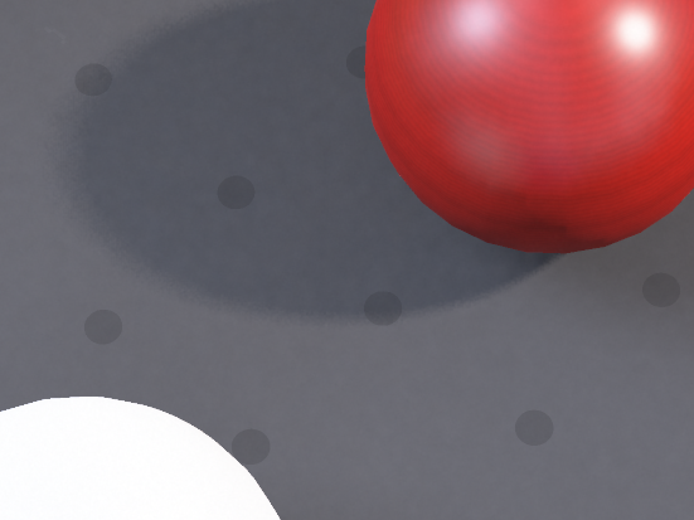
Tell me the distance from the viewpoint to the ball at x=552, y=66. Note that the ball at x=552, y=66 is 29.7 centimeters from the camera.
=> 29.7 centimeters, going by the figure you gave.
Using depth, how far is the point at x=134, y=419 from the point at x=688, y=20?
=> 5.6 centimeters
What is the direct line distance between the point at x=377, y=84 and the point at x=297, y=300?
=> Straight line: 2.3 centimeters.
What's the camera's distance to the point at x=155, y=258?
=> 32.3 centimeters.
